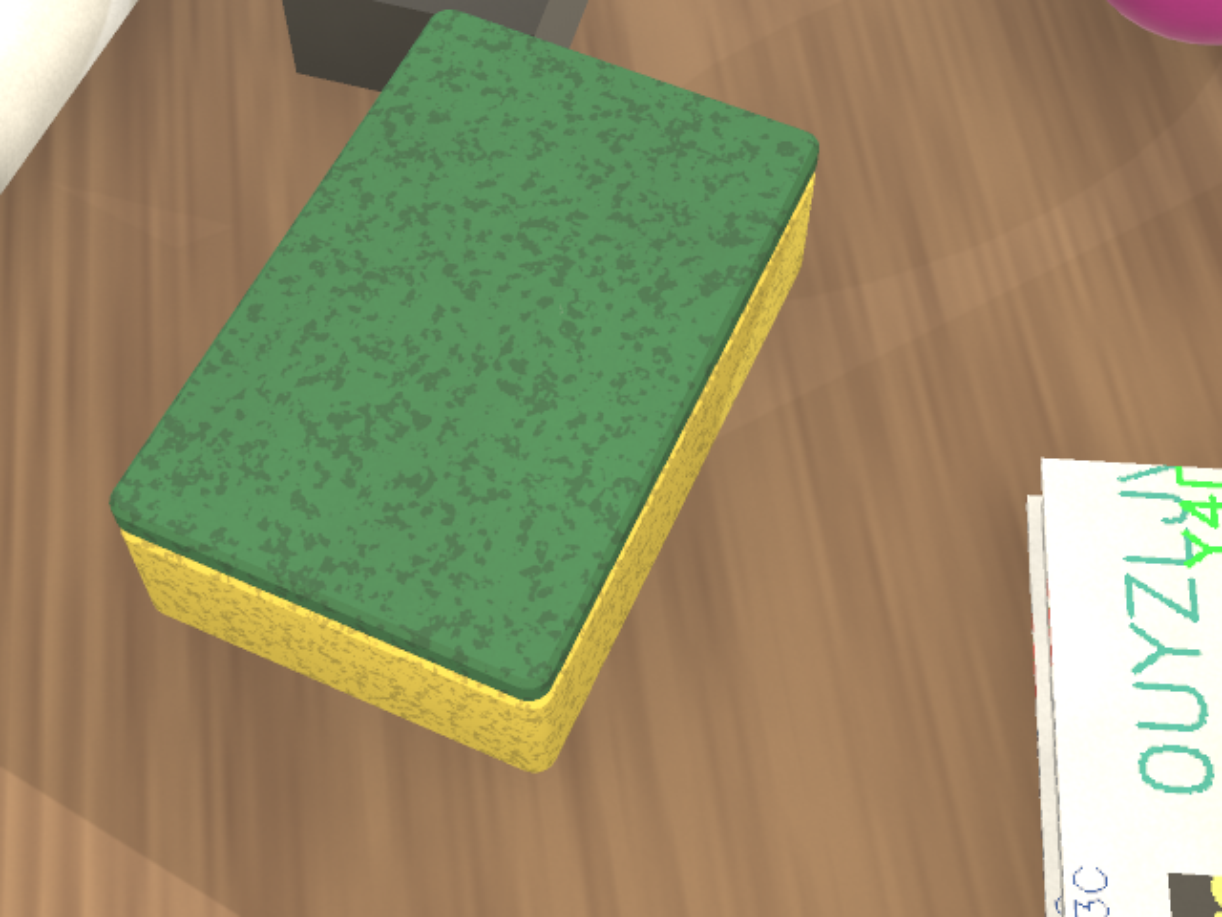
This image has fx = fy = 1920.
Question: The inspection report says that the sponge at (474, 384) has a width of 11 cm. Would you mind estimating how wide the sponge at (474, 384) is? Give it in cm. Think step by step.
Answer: Actual size ≈ 11.0 cm (given)
So the width is 11.0 cm.
